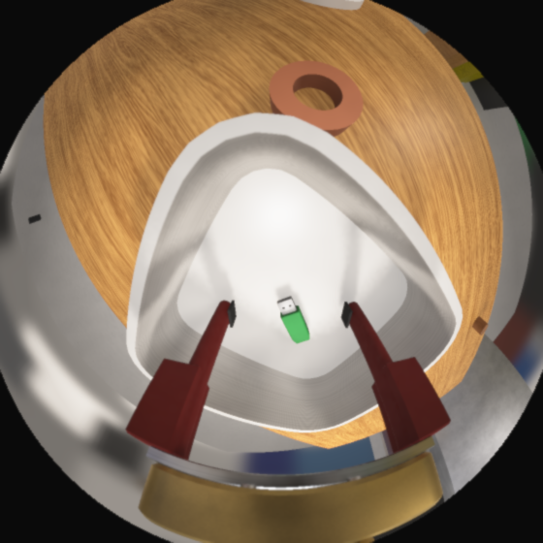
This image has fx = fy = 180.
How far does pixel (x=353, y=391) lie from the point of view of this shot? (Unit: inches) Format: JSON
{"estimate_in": 5.3}

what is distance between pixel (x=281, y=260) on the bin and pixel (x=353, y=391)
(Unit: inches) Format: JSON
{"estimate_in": 5.7}

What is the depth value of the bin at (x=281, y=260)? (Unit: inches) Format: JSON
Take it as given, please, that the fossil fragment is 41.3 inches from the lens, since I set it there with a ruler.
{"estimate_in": 5.1}

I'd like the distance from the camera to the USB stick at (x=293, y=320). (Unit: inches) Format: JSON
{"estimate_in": 5.4}

